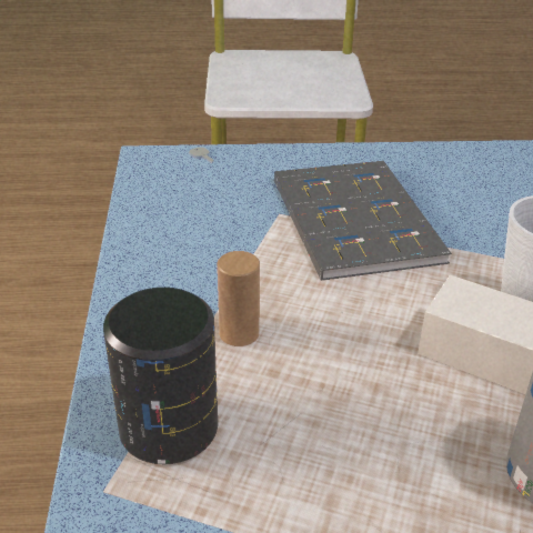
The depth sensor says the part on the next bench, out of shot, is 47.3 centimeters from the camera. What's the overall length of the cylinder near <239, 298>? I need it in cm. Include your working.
Distance from the camera ≈ 63.3 cm
Edge pixels: (238, 251), (238, 345)
Span in the image = 345 − 251 = 94 px
Focal length ≈ 760 px
Physical span = distance from the camera × span in the image ÷ focal length = 63.3 × 94 ÷ 760 = 7.8 cm
